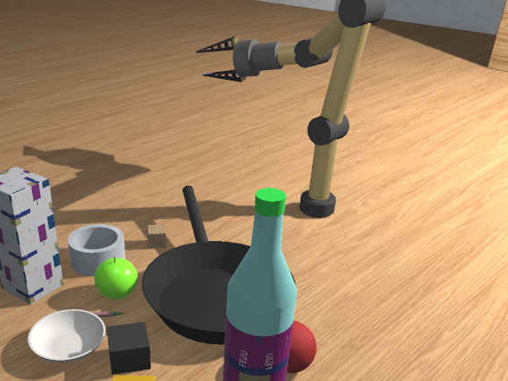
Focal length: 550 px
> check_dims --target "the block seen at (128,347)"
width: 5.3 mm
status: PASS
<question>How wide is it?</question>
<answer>About 5.3 cm, going by the photo. Is 5.3 mm a typo?</answer>
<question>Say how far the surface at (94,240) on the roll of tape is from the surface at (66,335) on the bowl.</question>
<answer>24.3 cm.</answer>
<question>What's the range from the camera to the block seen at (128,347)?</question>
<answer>73.3 cm.</answer>
